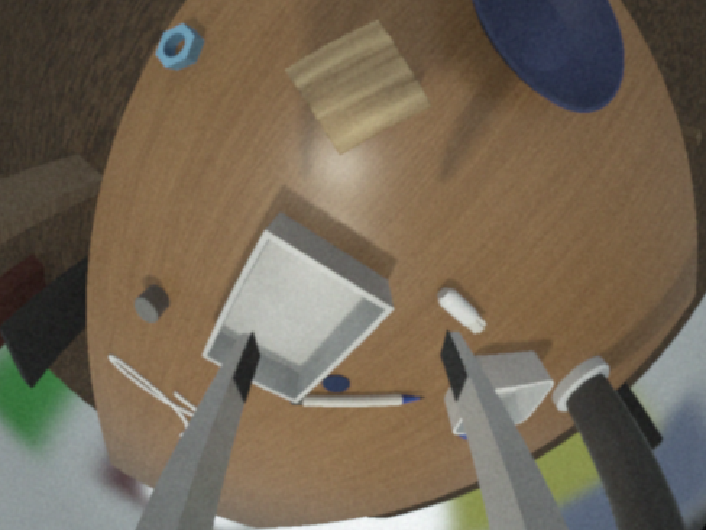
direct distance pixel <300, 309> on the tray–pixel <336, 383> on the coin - 88mm
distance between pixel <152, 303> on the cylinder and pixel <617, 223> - 399mm
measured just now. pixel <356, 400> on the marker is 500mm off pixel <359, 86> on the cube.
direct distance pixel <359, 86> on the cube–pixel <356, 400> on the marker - 500mm
